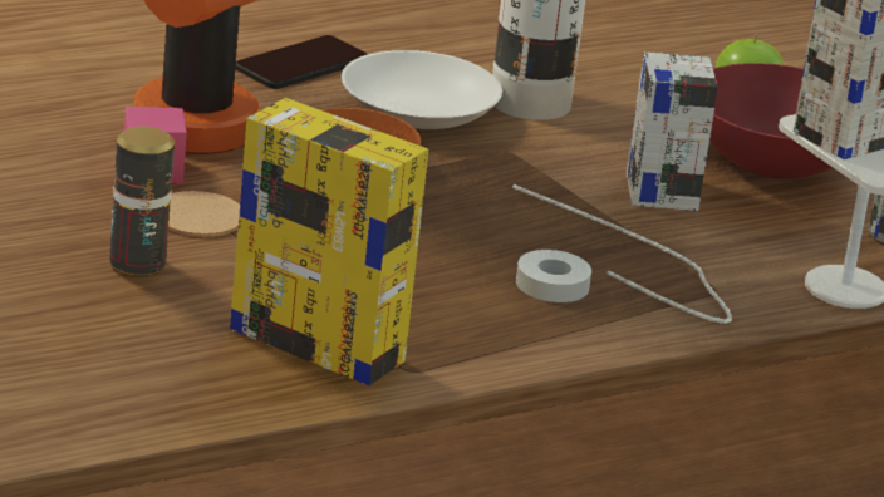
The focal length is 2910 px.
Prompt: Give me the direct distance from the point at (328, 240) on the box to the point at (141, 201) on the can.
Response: Estimated: 0.7 ft.

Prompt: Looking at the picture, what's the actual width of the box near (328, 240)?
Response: Looks like 0.5 ft.

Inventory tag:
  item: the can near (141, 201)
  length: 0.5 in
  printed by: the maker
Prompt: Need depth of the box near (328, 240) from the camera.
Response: 8.3 ft from the camera.

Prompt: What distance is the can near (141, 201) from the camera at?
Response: Its depth is about 8.8 ft.

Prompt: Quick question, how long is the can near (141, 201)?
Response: About 0.5 ft, going by the photo. Is 0.5 in a typo?

